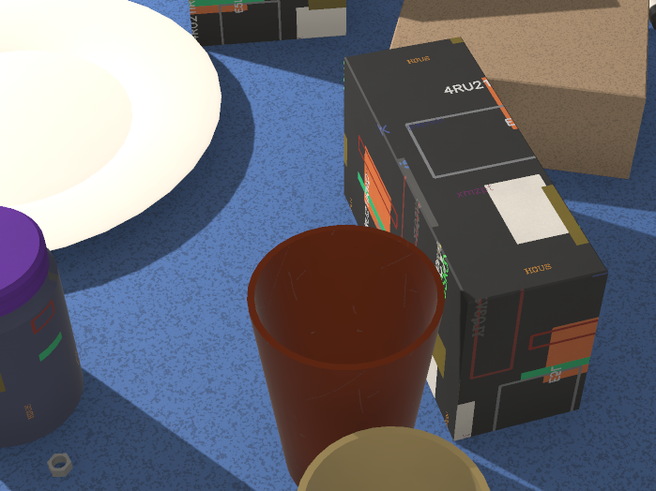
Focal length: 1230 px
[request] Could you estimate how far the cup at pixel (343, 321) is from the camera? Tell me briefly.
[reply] The camera is 56 cm from the cup at pixel (343, 321).
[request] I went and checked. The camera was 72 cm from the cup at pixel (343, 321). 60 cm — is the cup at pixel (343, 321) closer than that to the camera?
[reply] no
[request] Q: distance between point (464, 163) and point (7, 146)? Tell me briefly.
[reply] Straight line: 38 cm.
